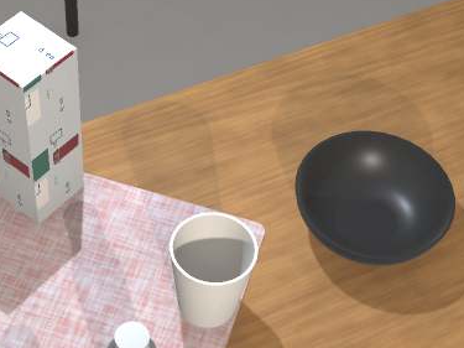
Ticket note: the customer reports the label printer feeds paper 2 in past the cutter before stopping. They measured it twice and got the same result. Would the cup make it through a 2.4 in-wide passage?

No

